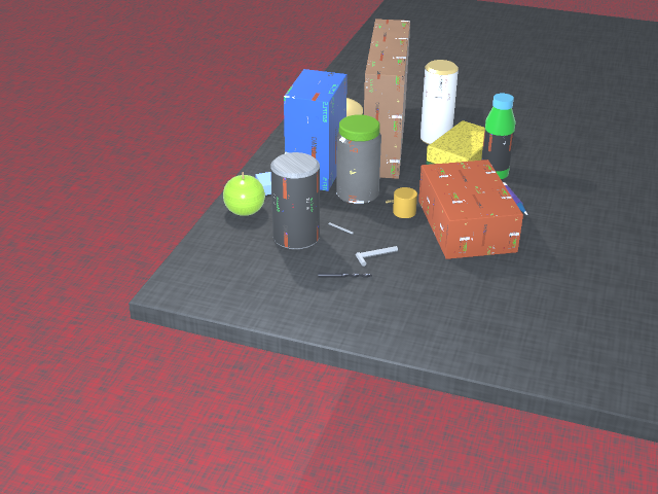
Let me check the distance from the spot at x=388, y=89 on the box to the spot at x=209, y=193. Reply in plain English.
The straight-line distance between the spot at x=388, y=89 on the box and the spot at x=209, y=193 is 56.1 in.
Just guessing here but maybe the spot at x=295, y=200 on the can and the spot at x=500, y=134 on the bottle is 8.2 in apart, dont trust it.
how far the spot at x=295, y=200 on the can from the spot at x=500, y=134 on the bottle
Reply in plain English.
The distance from the spot at x=295, y=200 on the can to the spot at x=500, y=134 on the bottle is 14.4 in.
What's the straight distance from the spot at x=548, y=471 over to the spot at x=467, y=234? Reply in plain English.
Taking depth into account, the spot at x=548, y=471 and the spot at x=467, y=234 are 31.4 in apart.
